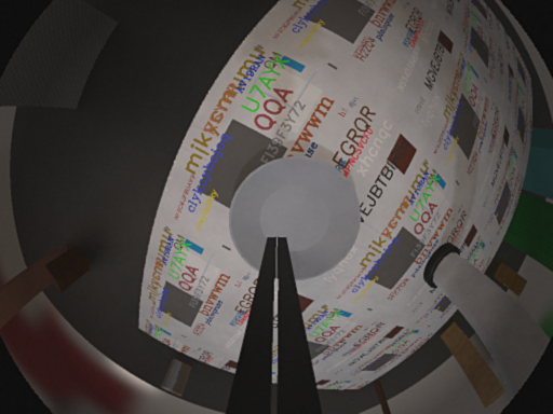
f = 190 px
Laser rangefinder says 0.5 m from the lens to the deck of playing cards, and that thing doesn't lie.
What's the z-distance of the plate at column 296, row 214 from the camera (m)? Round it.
0.22
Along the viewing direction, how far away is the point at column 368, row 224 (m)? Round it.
0.23
